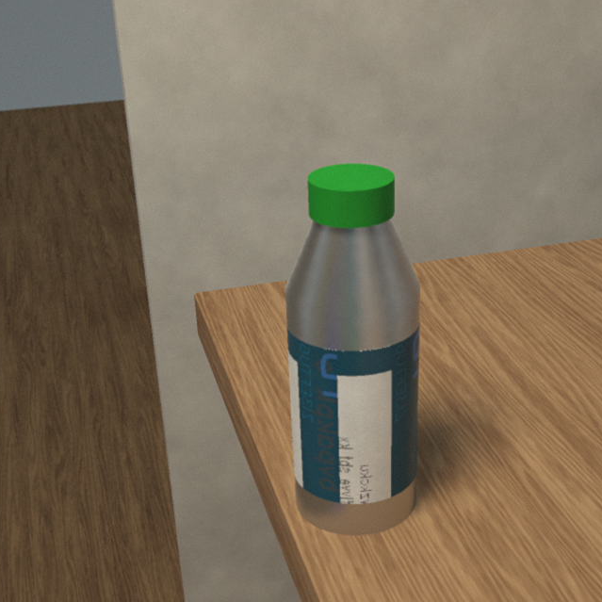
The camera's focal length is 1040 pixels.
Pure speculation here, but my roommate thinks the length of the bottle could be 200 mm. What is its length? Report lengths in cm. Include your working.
Distance from the camera ~ 38.2 cm
Endpoints: (352, 163), (352, 534)
Size in the image = 534 - 163 = 371 px
True size = distance from the camera * size in the image / focal length = 38.2 * 371 / 1040 = 13.6 cm
